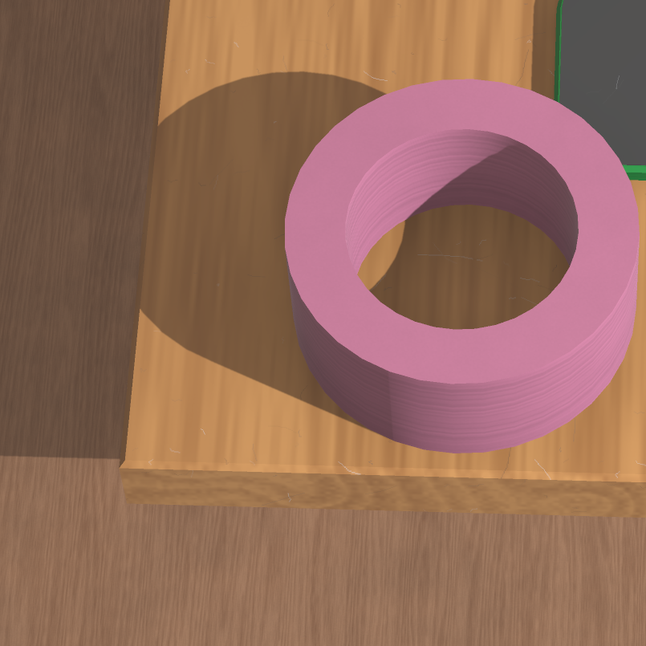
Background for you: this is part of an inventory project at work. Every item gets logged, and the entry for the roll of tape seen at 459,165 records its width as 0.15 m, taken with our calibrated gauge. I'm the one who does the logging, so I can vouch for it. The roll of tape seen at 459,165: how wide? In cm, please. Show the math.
Physical size = 15.0 cm (as stated)
There's nothing to calculate: the width is 15.0 cm.
